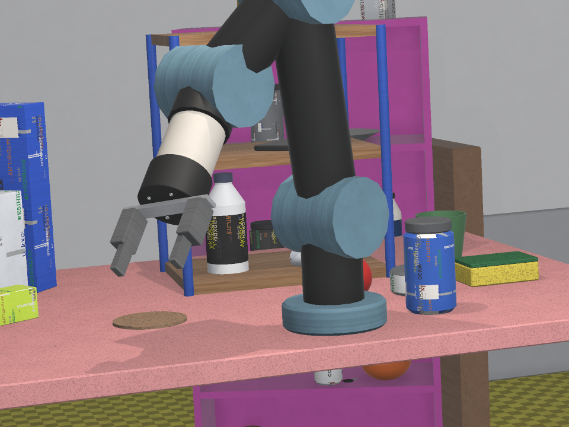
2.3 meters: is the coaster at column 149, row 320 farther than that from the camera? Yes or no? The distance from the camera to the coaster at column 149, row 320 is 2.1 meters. No
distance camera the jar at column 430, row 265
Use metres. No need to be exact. 2 meters
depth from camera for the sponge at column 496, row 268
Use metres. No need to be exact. 2.2 meters
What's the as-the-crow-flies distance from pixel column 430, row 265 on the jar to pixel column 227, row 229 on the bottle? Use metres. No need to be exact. 0.4 meters
